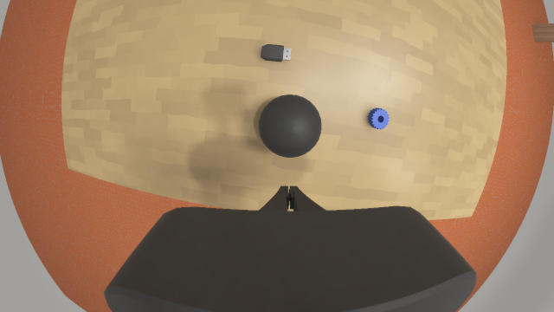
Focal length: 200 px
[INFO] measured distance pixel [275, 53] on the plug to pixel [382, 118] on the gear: 15.6 centimeters
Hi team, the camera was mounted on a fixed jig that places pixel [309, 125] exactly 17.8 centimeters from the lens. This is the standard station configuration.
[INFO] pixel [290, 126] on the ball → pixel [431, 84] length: 24 centimeters
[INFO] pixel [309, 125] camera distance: 17.8 centimeters
